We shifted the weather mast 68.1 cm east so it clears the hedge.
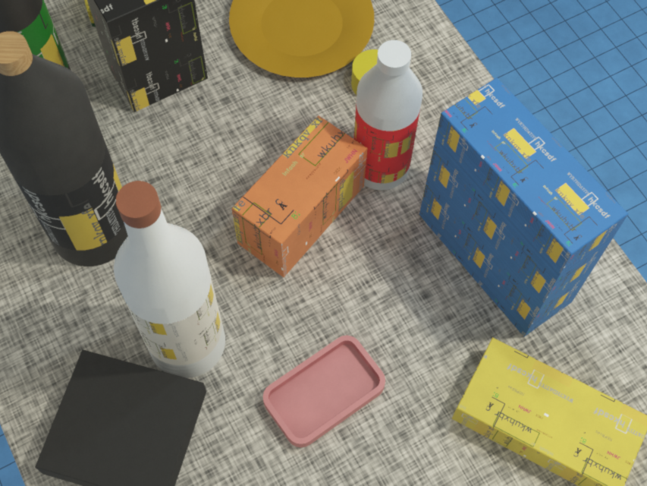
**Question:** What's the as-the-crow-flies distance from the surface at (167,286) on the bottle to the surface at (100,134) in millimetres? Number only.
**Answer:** 177

